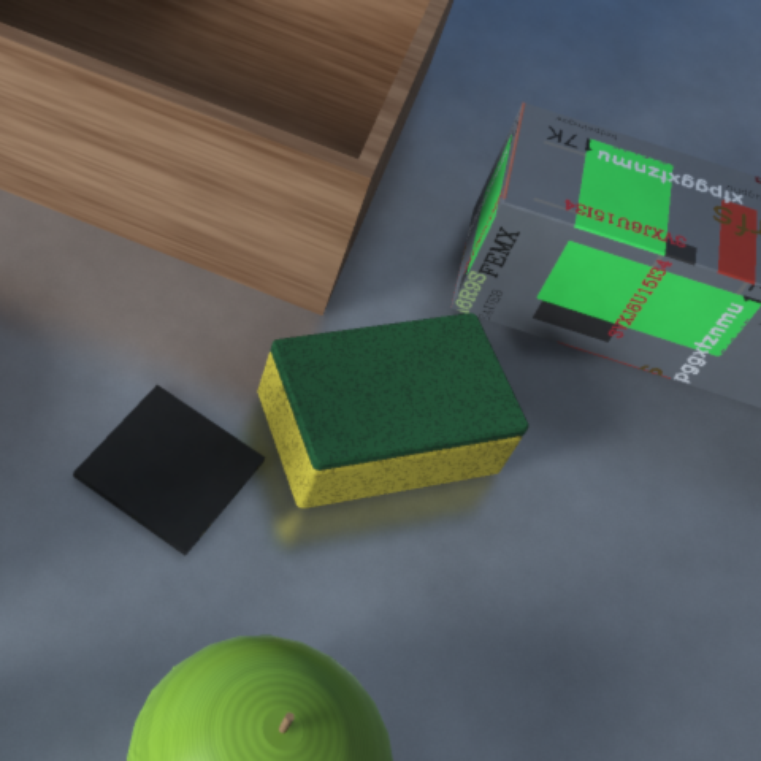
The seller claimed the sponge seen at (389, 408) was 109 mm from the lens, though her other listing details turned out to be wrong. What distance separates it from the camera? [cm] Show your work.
Actual span ≈ 6.5 cm
Edge pixels: (378, 326), (407, 488)
Apparent span = √((407 - 378)² + (488 - 326)²) = 165 px
Focal length ≈ 1250 px
Distance = focal length × actual span / apparent span = 1250 × 6.5 / 165 = 49.2 cm
